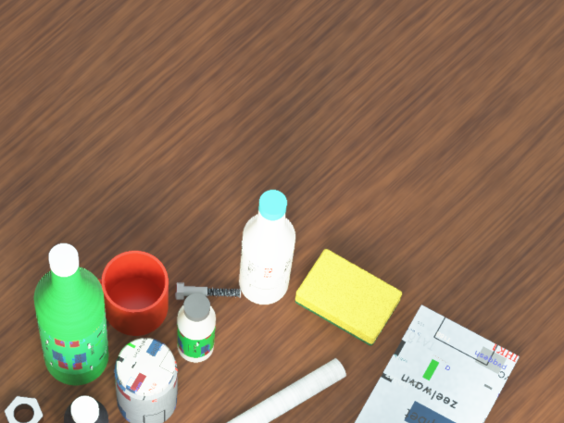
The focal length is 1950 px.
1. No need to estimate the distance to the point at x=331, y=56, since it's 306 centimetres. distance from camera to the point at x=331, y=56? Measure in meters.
3.06
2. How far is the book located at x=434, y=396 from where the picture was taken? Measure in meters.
2.82
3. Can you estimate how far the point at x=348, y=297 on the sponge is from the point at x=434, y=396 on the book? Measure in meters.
0.19
